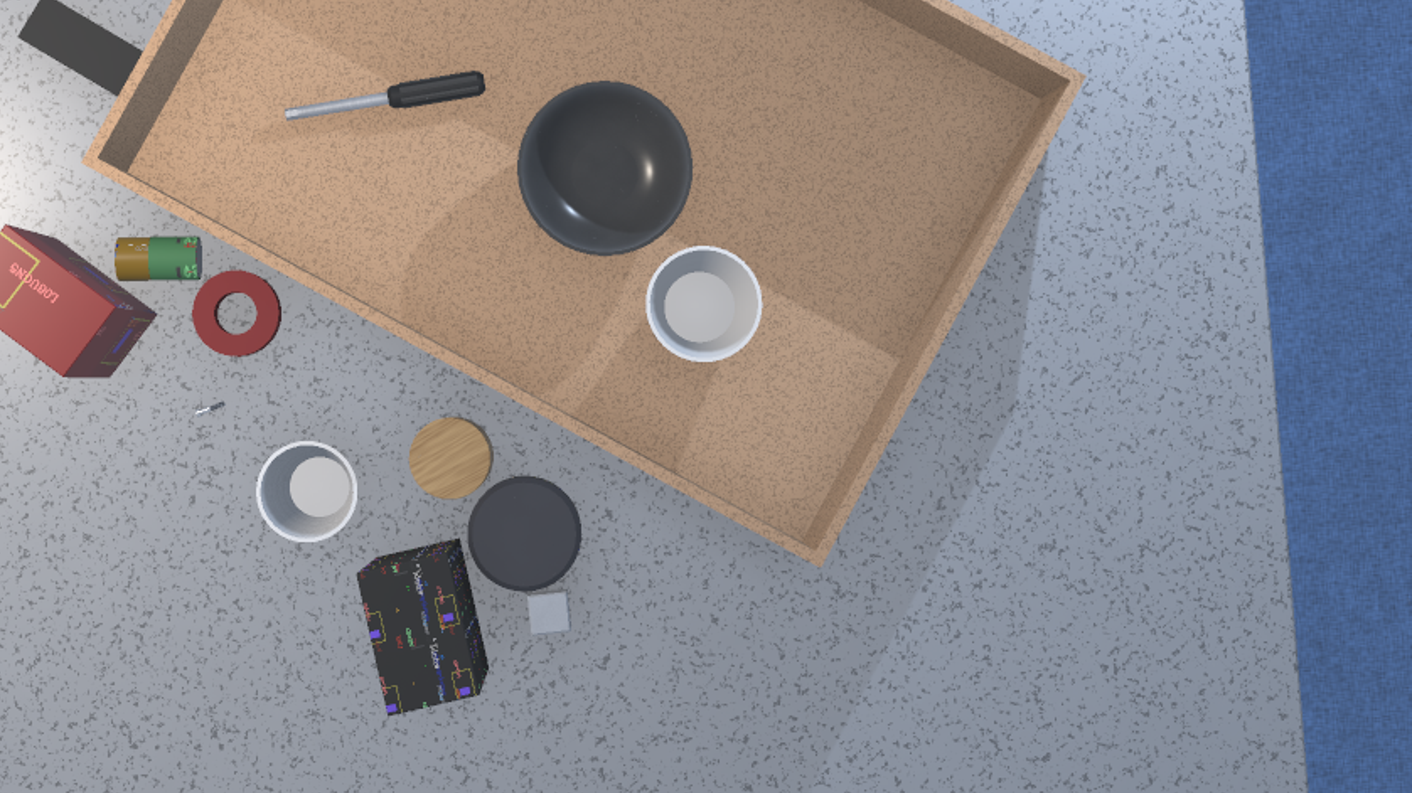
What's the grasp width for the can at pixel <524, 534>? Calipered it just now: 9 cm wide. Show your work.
True size = 9.0 cm (your figure)
There's nothing to calculate: the width is 9.0 cm.
